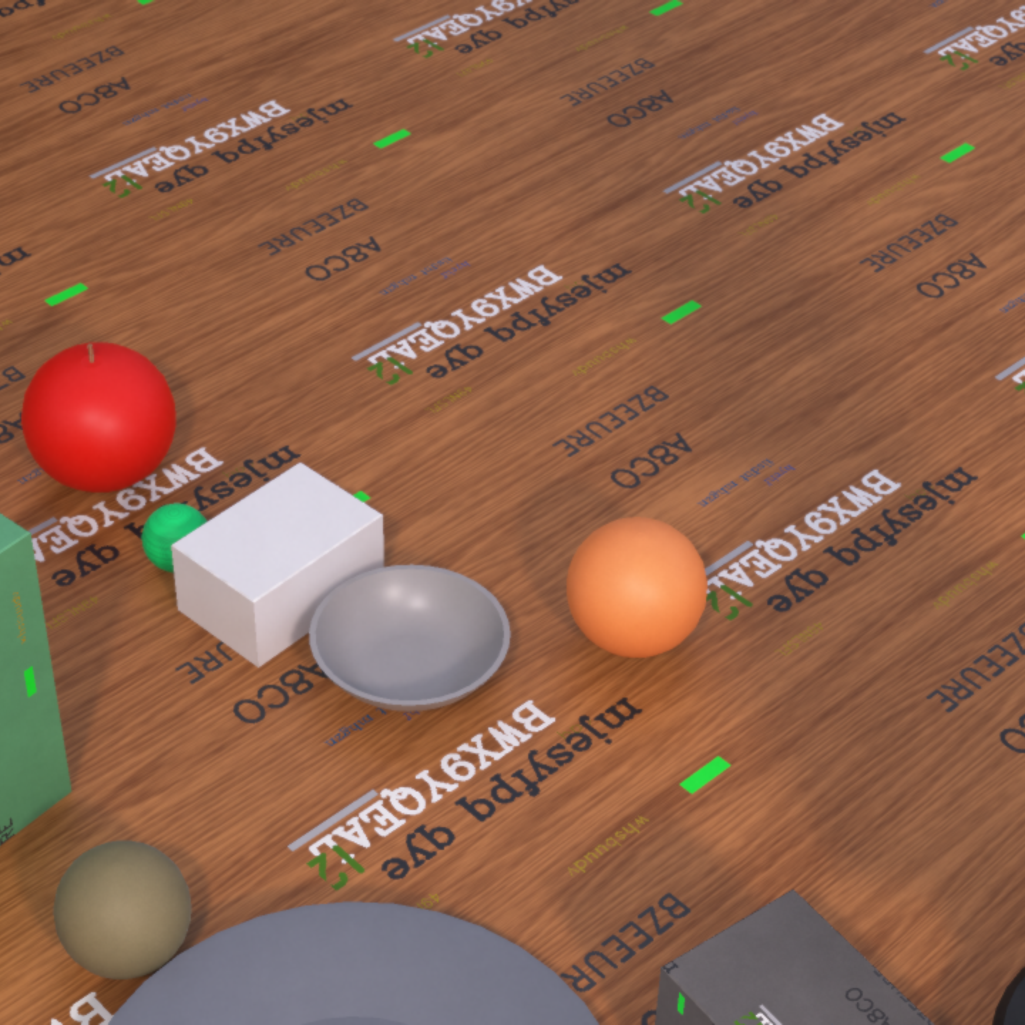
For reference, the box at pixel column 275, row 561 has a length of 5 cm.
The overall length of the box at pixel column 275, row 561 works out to 5 cm.
